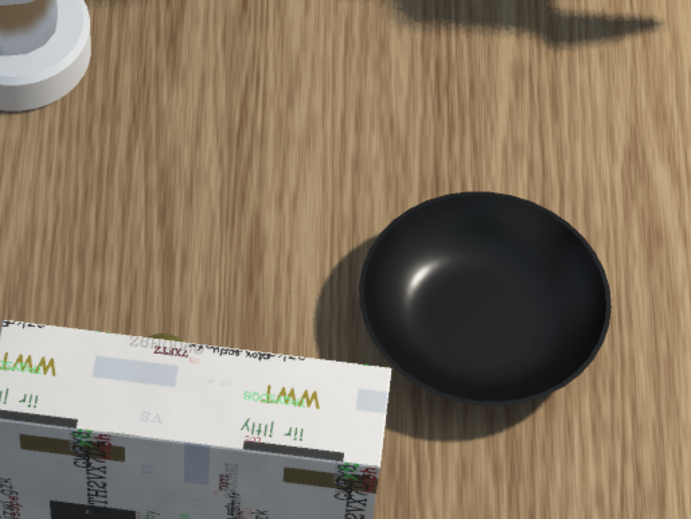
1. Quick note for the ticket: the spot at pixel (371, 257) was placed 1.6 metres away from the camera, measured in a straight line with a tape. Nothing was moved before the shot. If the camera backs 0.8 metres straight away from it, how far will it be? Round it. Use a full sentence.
That would be 2.4 metres.
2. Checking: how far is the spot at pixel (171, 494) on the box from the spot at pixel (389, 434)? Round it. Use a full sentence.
Measured in 3D, the distance from the spot at pixel (171, 494) on the box to the spot at pixel (389, 434) is 0.3 metres.
